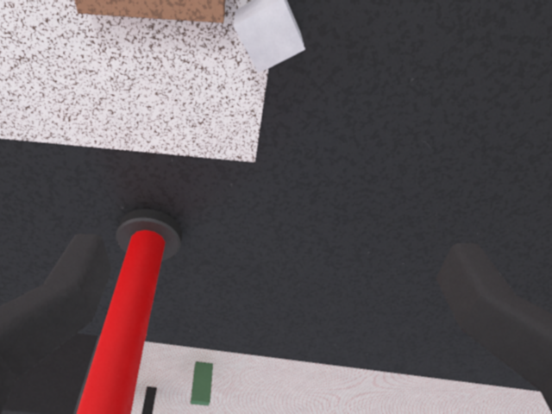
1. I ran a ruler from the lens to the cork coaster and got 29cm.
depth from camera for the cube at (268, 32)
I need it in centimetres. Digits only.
33.7
